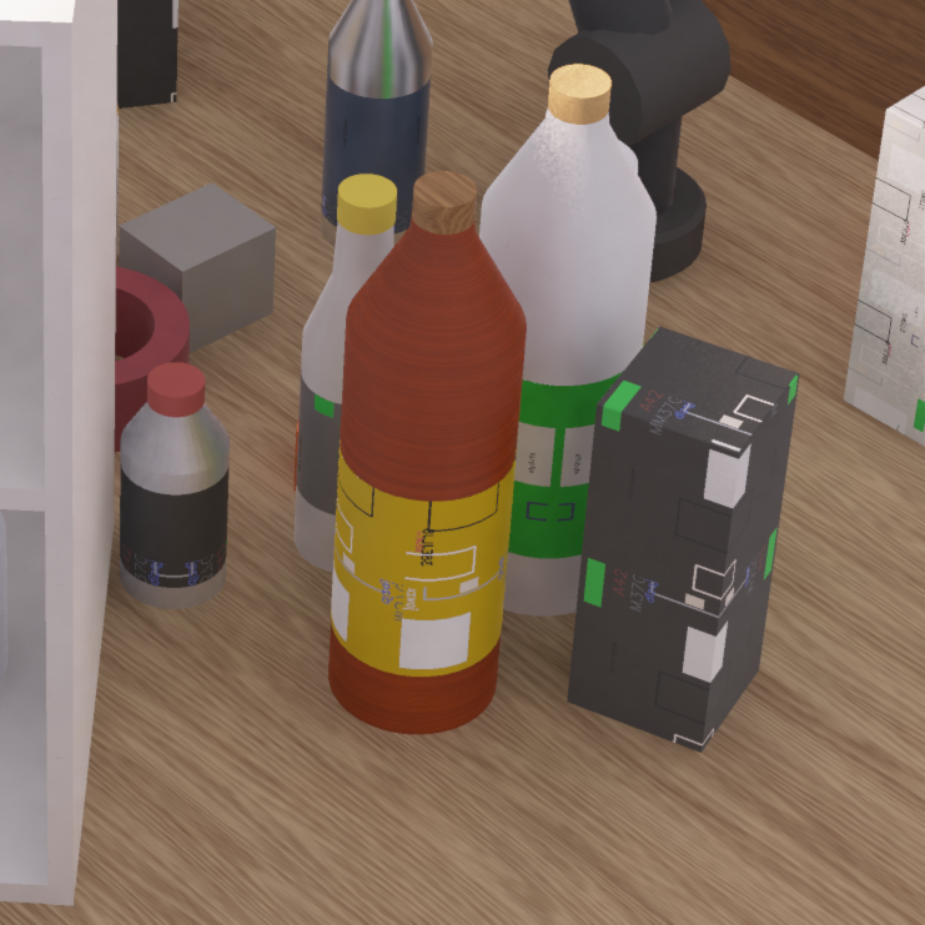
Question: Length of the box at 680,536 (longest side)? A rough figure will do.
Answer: 0.2 m.

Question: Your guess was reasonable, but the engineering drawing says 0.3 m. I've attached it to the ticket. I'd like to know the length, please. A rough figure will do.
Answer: 0.3 m.

